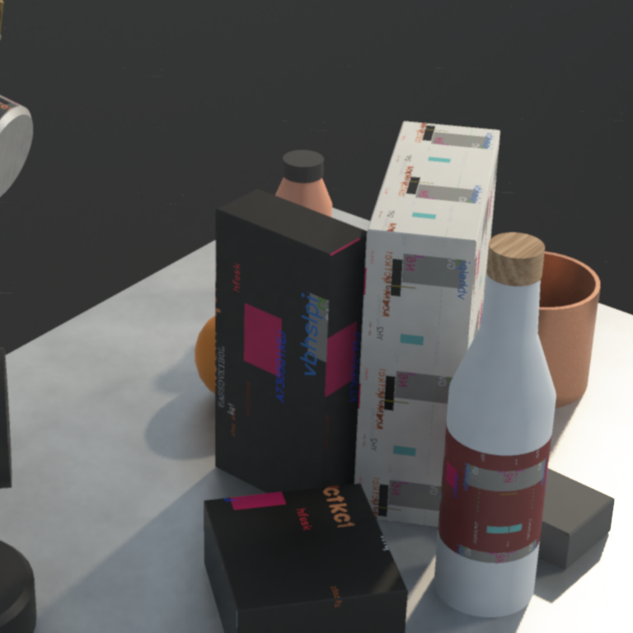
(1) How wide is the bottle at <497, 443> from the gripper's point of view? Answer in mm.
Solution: 58 millimeters
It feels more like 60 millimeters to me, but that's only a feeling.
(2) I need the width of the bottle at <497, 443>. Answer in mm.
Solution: The bottle at <497, 443>: about 58 millimeters.
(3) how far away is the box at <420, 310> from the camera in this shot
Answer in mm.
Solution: It's about 1047 millimeters away.
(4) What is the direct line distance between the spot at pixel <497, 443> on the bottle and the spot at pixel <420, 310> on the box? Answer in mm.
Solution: About 103 millimeters.
